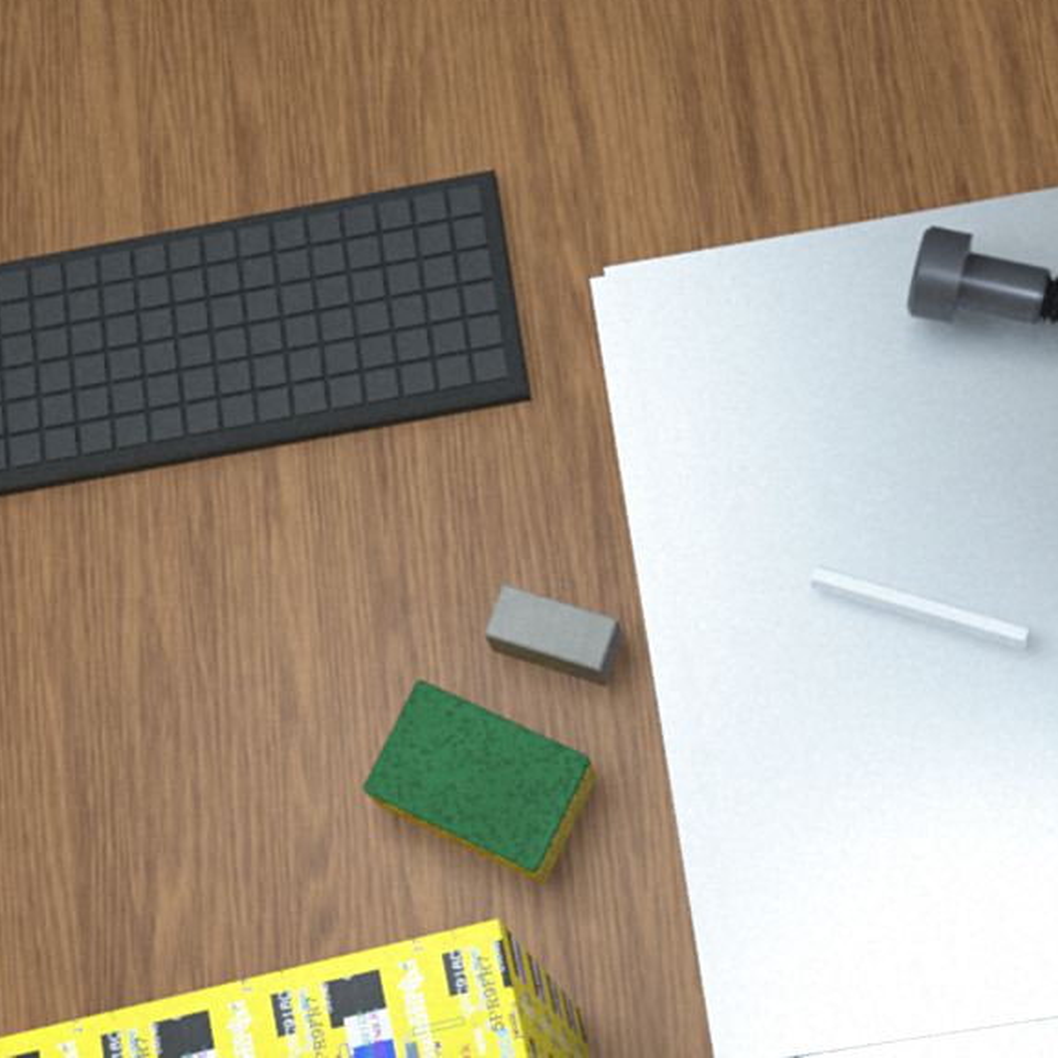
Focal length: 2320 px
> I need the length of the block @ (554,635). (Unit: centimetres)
about 6.3 centimetres
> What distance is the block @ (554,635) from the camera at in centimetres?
about 112.3 centimetres
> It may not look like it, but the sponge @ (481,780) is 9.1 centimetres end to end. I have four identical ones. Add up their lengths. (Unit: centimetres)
36.4 centimetres
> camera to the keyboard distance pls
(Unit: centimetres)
about 113.7 centimetres
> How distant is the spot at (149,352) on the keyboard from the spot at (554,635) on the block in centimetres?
about 25.4 centimetres
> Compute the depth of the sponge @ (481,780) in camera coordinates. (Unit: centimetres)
about 102.8 centimetres
